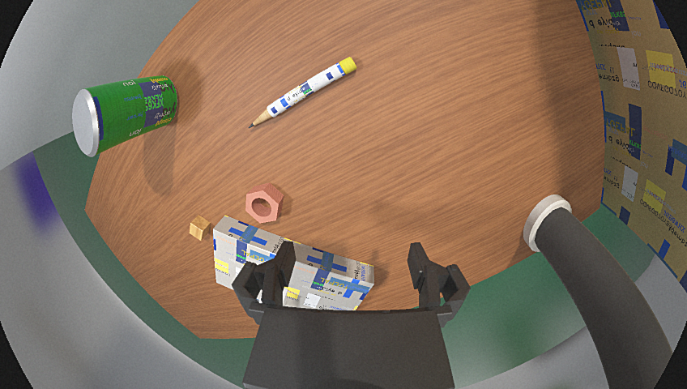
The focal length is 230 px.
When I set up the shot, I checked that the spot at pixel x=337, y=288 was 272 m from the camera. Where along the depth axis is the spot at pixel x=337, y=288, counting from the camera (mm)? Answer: It looks closer to 272 millimetres, so I'd double-check that 272 m.
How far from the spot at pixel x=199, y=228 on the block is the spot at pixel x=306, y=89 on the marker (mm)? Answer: 228 millimetres or so.
